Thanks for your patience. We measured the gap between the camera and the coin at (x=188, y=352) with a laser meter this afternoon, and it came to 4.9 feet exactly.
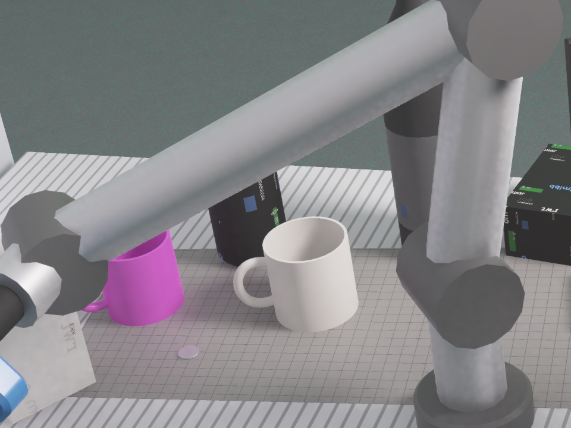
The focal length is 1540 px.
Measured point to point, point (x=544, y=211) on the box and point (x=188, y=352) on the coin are 1.2 feet apart.
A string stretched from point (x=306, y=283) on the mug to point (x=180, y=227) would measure 0.9 feet.
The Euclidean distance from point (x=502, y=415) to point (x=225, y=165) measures 1 foot.
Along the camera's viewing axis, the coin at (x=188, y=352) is 4.9 feet out.
